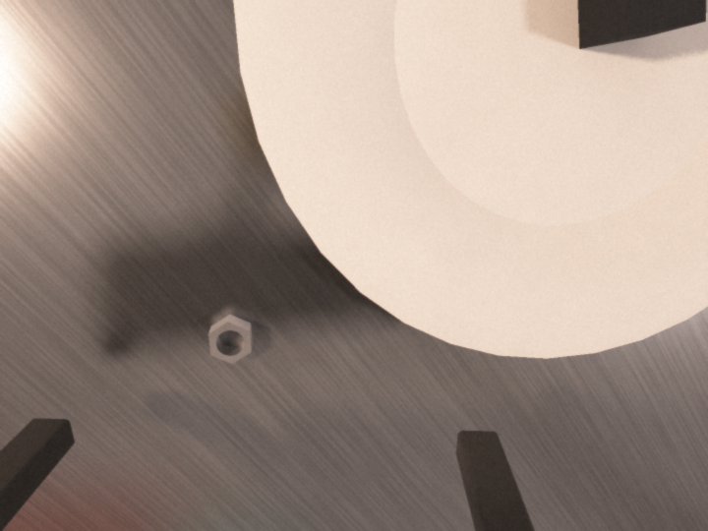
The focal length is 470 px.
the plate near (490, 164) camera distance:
152 mm.
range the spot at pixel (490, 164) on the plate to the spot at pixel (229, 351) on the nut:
104 mm.
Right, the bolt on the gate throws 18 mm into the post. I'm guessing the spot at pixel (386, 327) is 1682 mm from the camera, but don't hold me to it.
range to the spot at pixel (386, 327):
167 mm.
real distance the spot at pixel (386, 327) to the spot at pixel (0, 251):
122 mm.
